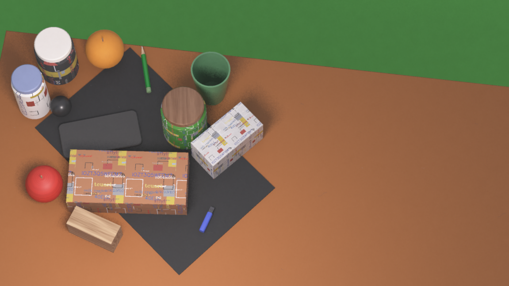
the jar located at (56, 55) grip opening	8 cm
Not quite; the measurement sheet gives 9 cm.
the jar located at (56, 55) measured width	9 cm
